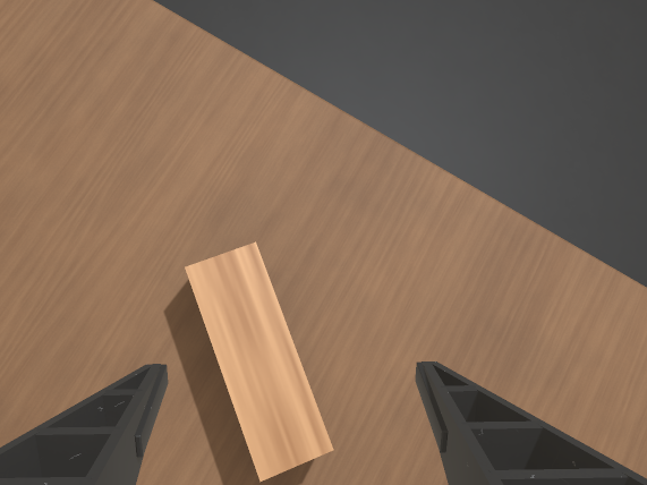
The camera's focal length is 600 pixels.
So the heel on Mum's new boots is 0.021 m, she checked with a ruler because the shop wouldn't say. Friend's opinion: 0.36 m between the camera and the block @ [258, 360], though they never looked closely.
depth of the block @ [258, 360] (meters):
0.307
